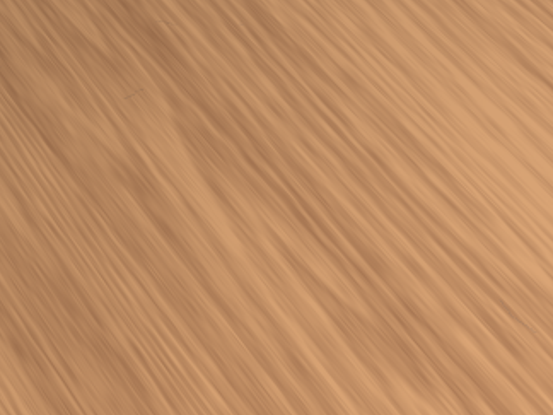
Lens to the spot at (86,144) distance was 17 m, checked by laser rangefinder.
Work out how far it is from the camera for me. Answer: It looks closer to 17 inches, so I'd double-check that 17 m.
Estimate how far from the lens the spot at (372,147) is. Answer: 16 inches
